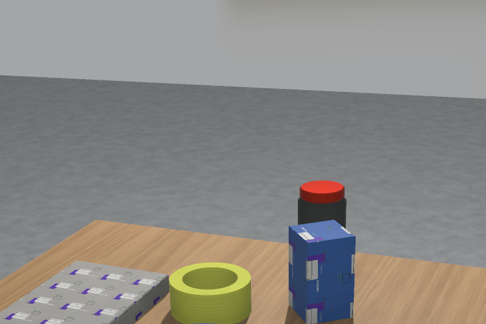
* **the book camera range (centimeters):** 122
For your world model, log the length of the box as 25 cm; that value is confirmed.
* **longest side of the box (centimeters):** 25
